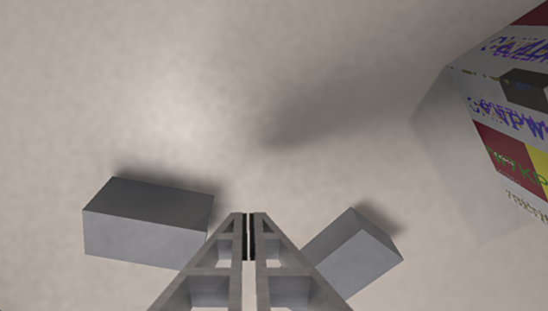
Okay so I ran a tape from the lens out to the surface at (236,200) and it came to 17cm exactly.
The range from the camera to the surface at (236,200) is 17cm.
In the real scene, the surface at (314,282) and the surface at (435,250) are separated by 14cm, point to point.
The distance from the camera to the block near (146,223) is 13cm.
